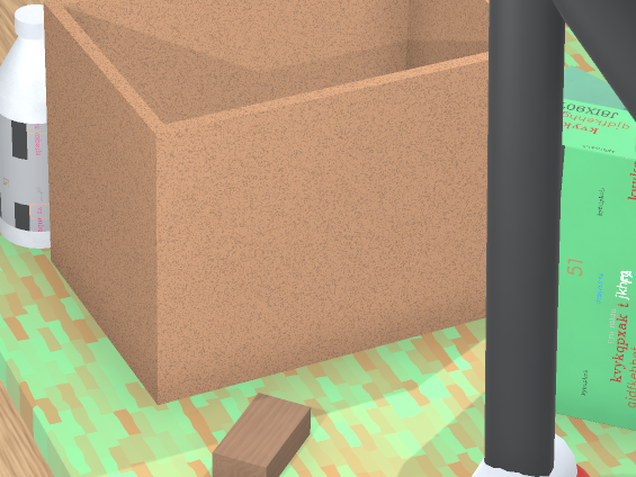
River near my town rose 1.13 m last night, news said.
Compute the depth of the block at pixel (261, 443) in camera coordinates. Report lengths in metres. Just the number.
1.96
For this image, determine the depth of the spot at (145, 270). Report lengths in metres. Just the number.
1.99
